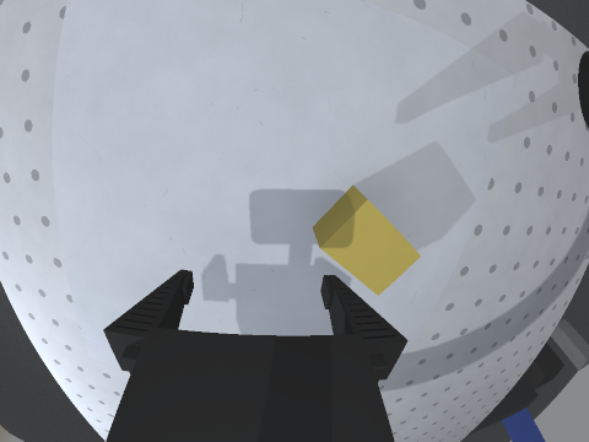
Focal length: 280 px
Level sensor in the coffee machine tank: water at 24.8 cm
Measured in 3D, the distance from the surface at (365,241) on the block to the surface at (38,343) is 38.9 cm.
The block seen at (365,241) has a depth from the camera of 16.9 cm.
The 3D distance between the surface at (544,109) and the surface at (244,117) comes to 26.2 cm.
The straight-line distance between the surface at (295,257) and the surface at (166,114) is 13.1 cm.
